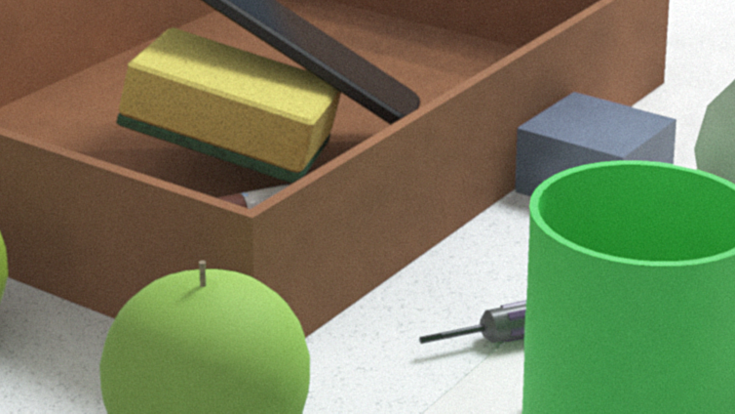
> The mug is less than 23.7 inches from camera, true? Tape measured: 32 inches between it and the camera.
No.
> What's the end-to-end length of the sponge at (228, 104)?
~5.3 inches.
